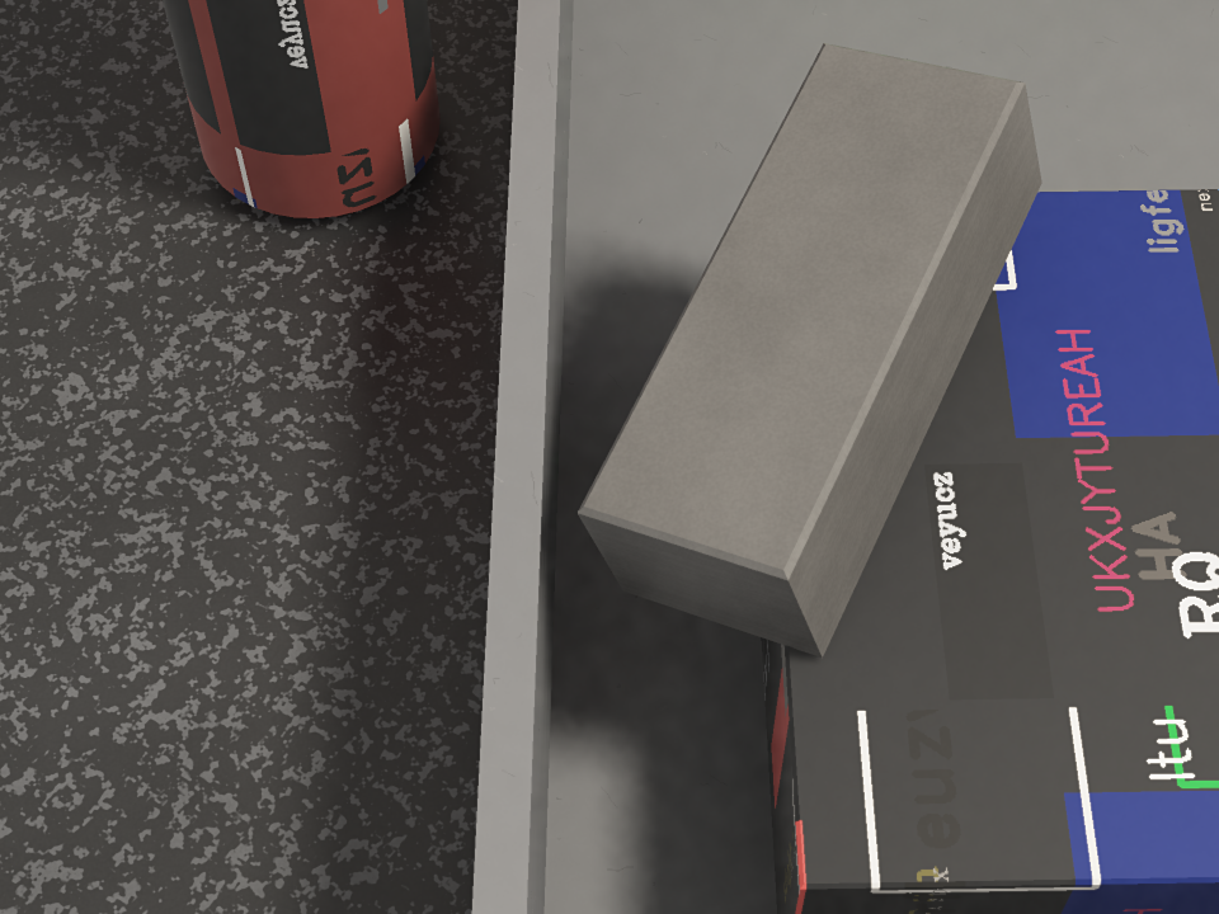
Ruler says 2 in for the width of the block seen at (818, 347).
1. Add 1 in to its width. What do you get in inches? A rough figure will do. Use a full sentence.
That comes to 3 in.
